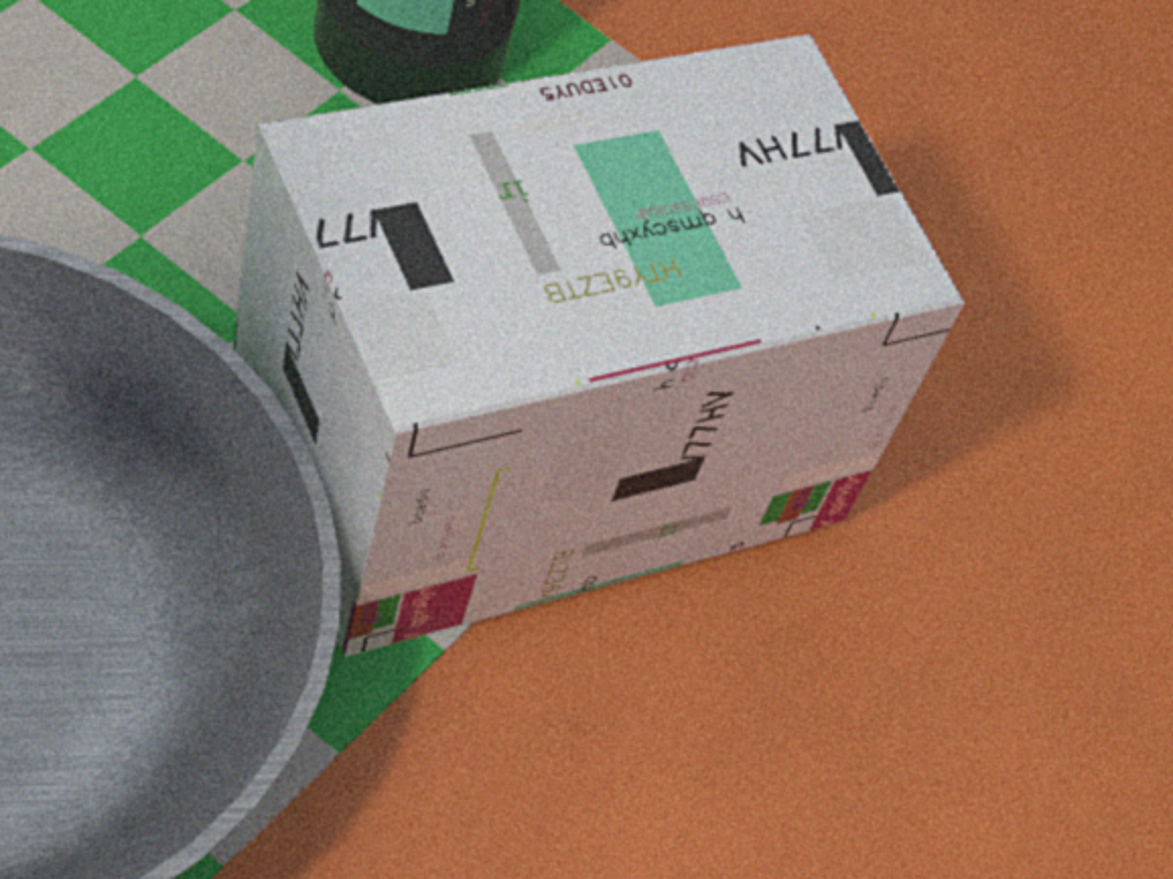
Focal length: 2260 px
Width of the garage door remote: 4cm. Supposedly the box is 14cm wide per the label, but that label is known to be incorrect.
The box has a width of 12cm.
